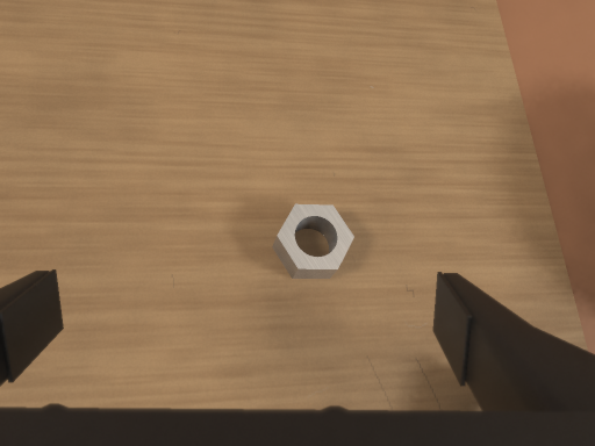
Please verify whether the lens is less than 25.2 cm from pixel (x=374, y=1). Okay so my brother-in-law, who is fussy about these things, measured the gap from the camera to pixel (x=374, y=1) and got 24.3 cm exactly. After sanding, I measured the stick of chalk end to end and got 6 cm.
Yes.

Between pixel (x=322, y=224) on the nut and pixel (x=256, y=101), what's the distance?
5.9 cm.

